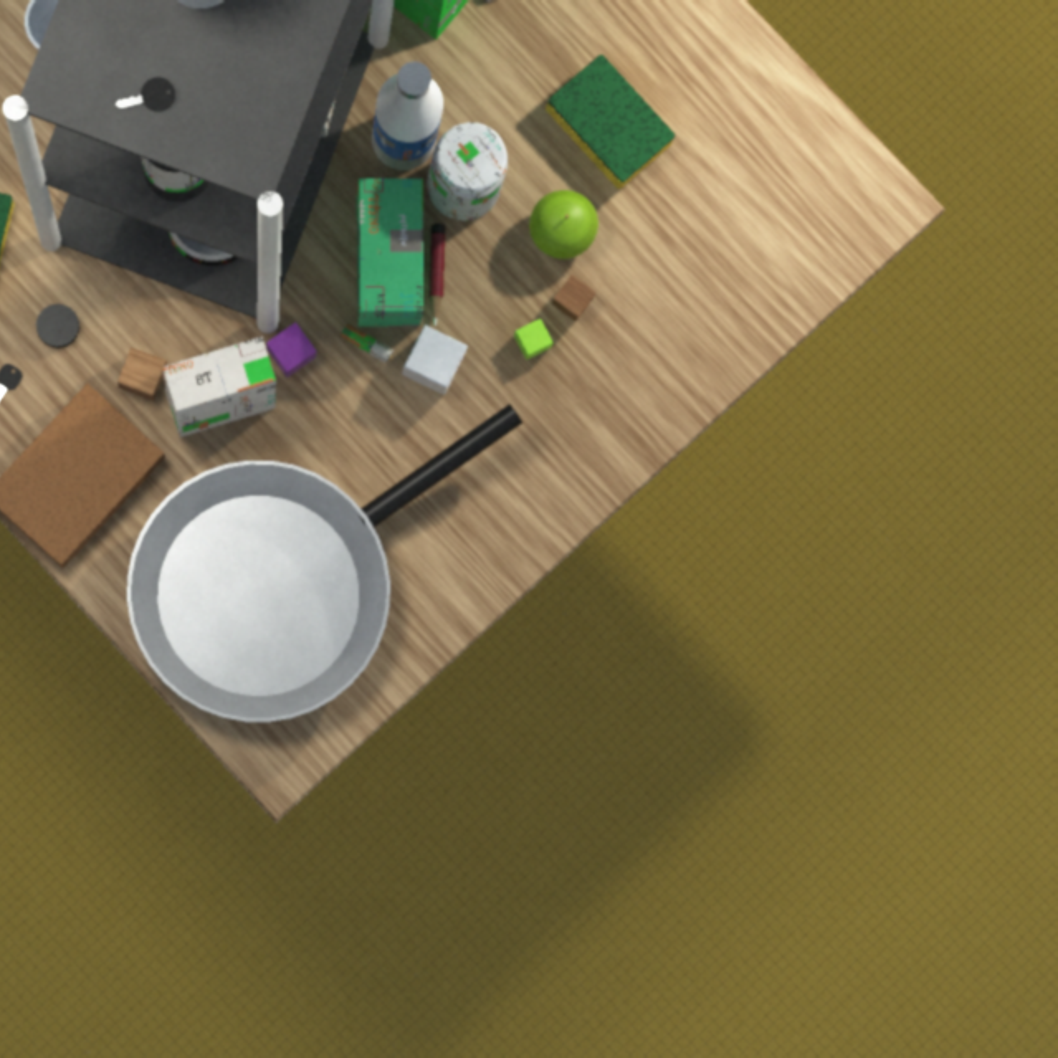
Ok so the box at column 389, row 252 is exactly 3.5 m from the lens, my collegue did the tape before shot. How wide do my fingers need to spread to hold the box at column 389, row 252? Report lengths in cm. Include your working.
Distance = 350.0 cm (as stated)
Opposite edges: (357, 252), (422, 252)
Apparent size = 422 - 357 = 65 px
Focal length ~ 3710 px
Real size = distance * apparent size / focal length = 350.0 * 65 / 3710 = 6.1 cm
